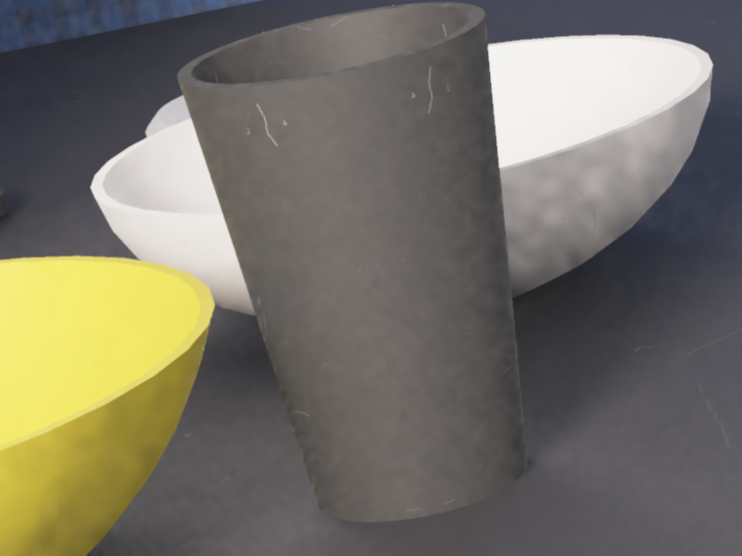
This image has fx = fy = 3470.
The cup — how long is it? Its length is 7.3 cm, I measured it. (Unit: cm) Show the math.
True span: about 7.3 cm (from the question)
Answer: 7.3 cm
